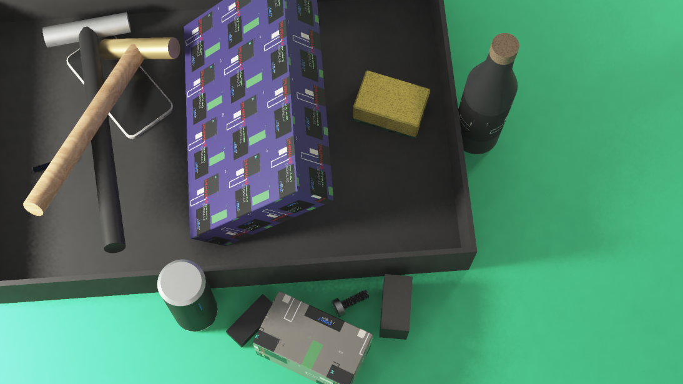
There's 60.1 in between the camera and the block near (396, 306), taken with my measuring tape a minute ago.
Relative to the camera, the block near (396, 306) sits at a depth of 60.1 in.
